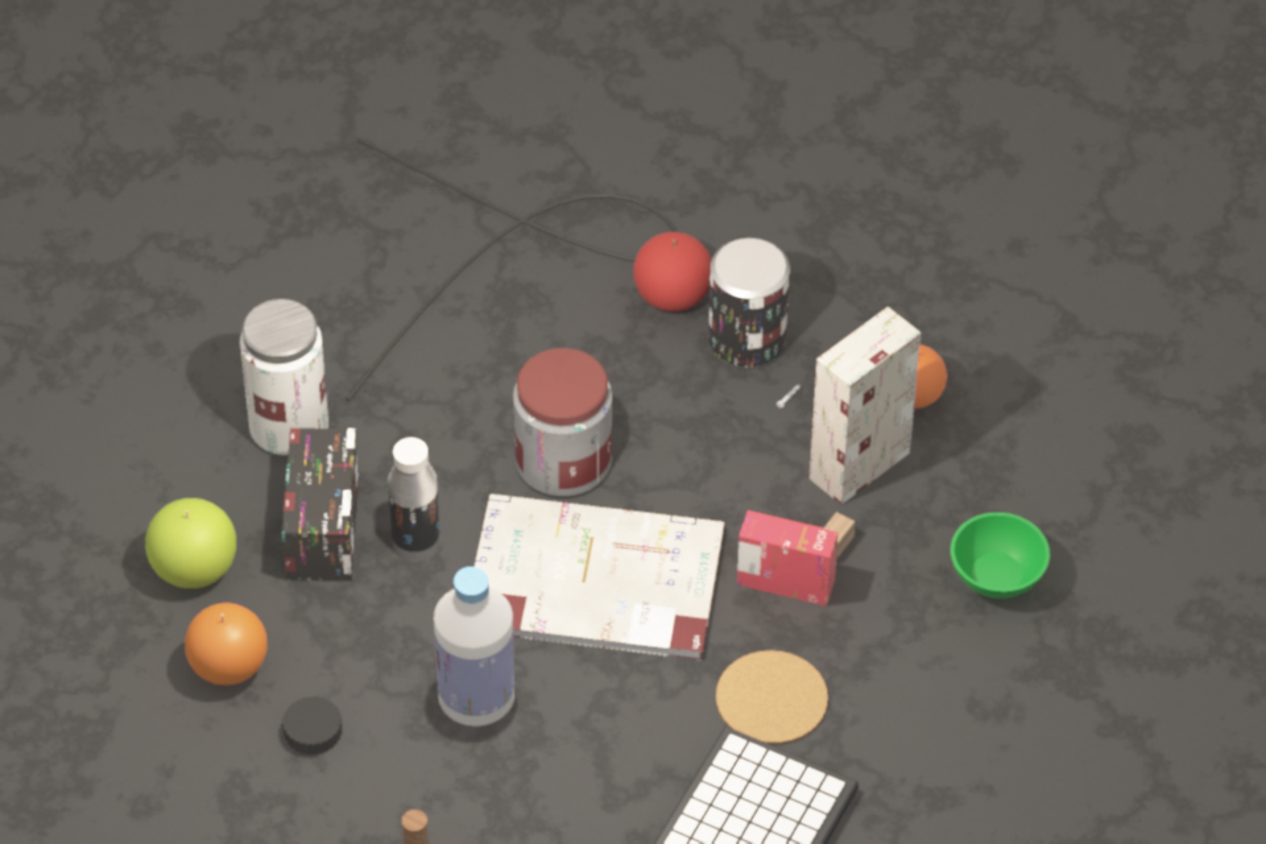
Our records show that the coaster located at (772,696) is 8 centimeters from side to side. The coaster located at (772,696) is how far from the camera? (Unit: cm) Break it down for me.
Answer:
True size = 8.0 cm (your figure)
Endpoints: (723, 675), (821, 716)
Apparent size = √((821 − 723)² + (716 − 675)²) = 106 px
Focal length ≈ 4030 px
Depth = focal length × true size / apparent size = 4030 × 8.0 / 106 = 304.2 cm
